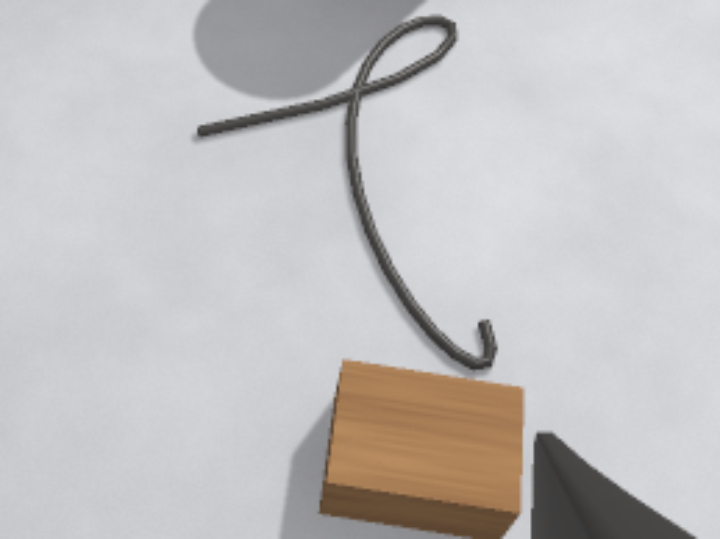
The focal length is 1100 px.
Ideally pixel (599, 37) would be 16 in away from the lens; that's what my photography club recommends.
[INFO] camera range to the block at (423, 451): 10.9 in
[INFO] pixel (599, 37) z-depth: 15.1 in
